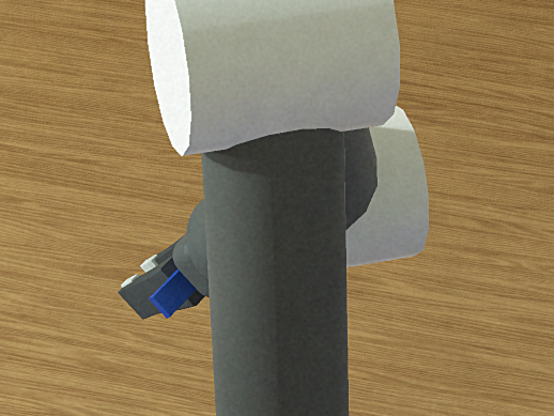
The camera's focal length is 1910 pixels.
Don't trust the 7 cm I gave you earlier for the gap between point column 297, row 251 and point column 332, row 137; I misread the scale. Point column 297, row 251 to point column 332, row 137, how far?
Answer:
5 cm
